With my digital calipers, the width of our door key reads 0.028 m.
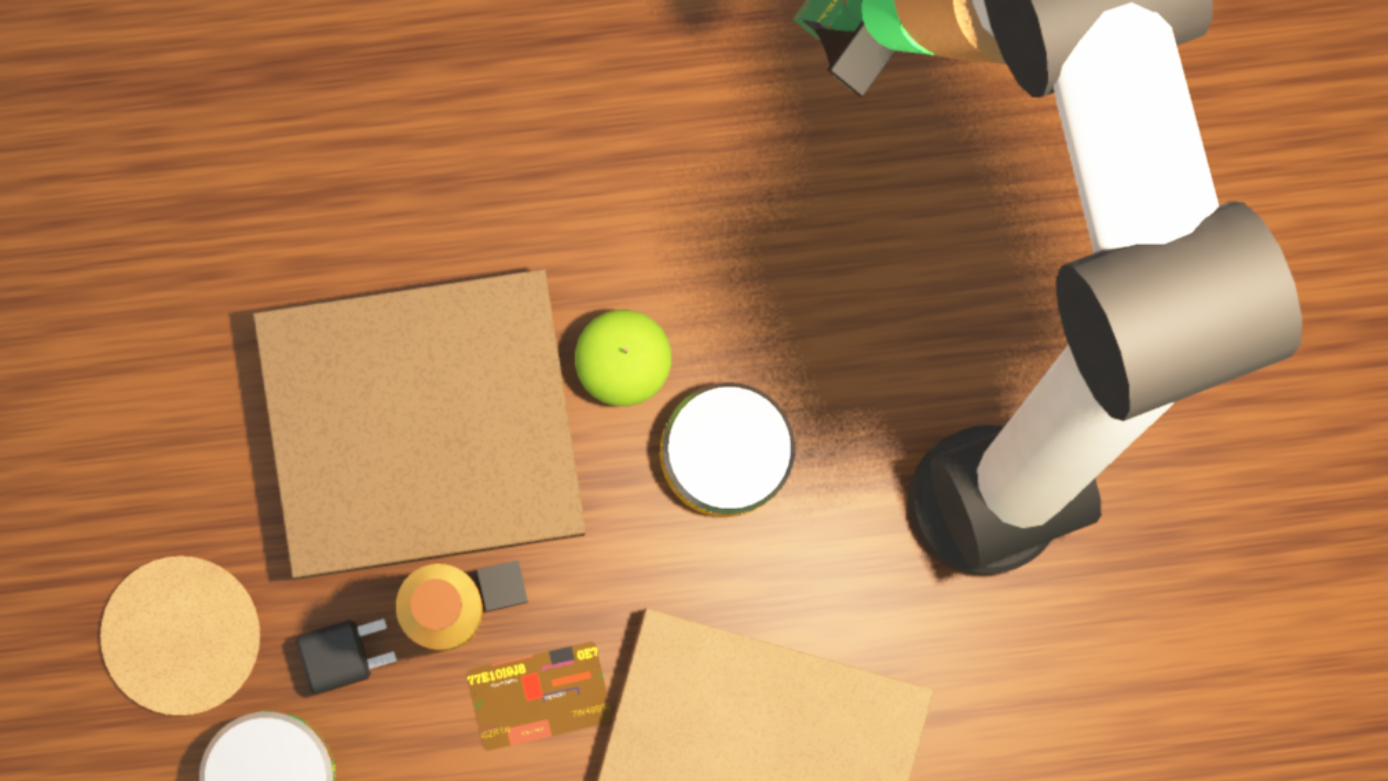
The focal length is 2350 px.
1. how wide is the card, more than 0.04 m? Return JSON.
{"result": true}
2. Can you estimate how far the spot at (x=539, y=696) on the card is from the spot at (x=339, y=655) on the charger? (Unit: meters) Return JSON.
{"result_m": 0.13}
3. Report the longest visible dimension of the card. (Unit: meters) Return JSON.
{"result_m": 0.08}
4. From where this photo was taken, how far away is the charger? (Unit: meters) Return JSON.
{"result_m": 1.5}
